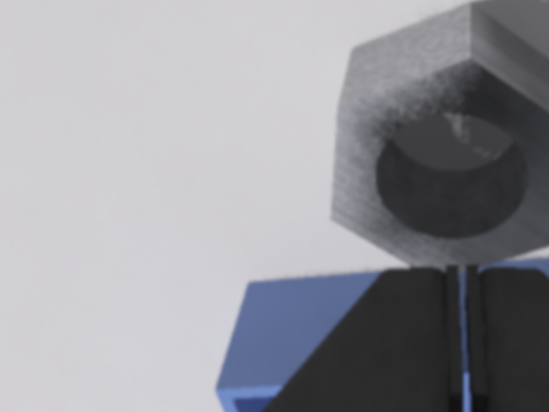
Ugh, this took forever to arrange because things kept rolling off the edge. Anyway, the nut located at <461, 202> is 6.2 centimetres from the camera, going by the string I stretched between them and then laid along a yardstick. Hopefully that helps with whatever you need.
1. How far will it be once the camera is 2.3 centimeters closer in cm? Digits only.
3.9
